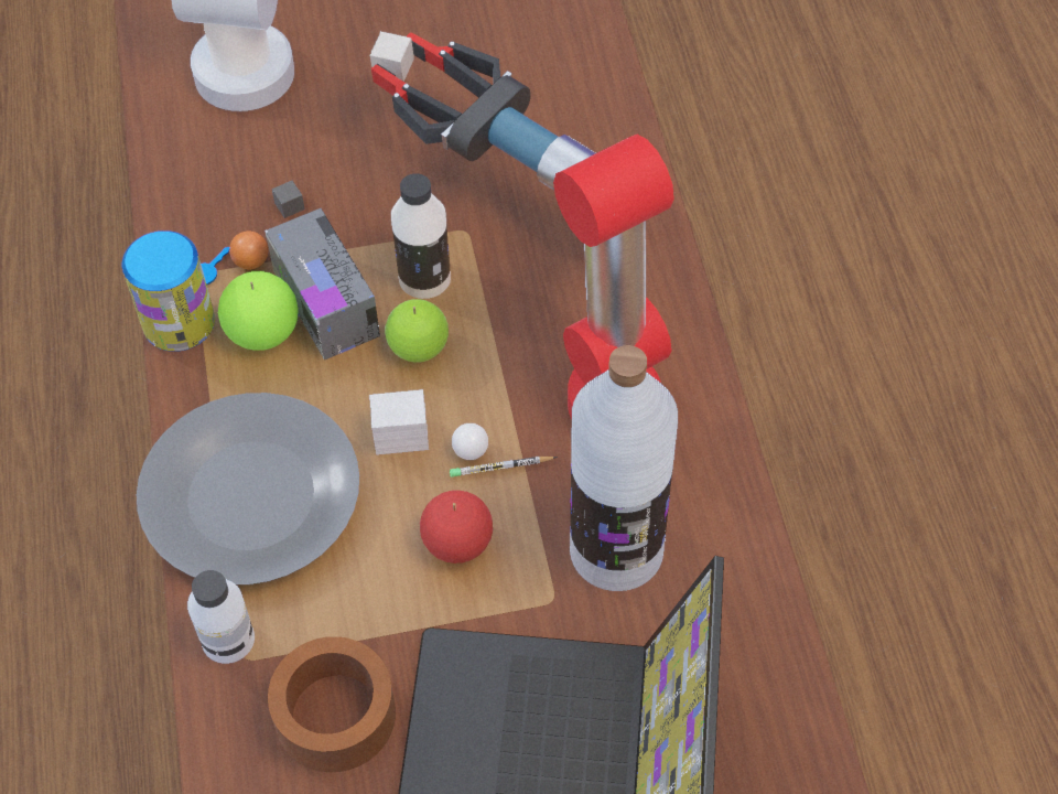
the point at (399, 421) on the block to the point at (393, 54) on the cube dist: 0.4 m
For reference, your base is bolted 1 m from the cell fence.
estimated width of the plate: 0.2 m
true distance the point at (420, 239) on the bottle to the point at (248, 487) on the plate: 0.3 m
